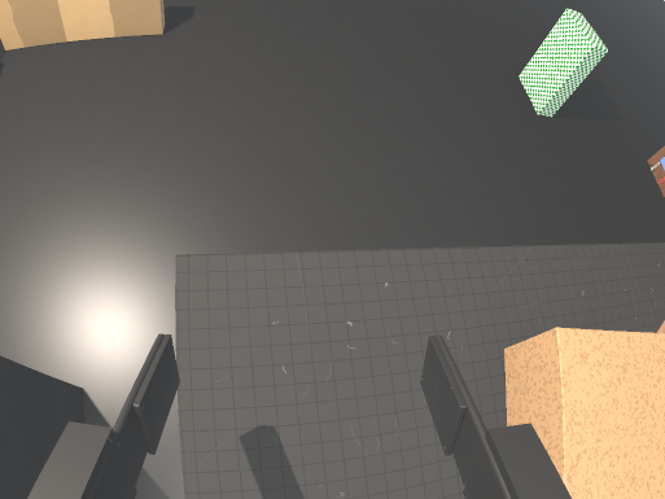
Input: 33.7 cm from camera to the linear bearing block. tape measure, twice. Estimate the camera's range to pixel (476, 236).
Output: about 116.7 cm
